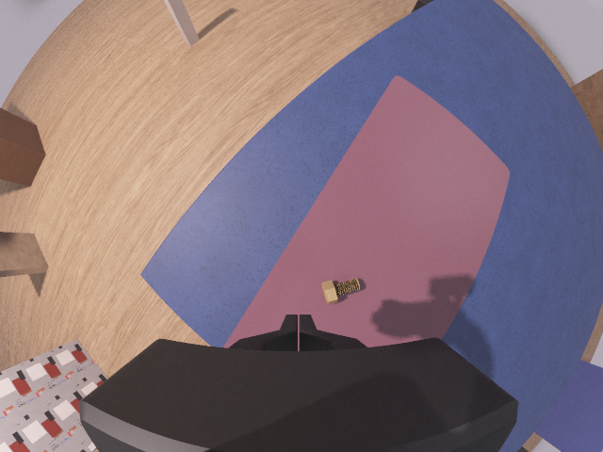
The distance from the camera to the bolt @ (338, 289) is 265 millimeters.
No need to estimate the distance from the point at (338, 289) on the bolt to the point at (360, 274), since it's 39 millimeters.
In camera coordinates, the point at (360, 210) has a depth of 291 millimeters.
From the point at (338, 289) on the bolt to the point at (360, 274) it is 39 millimeters.
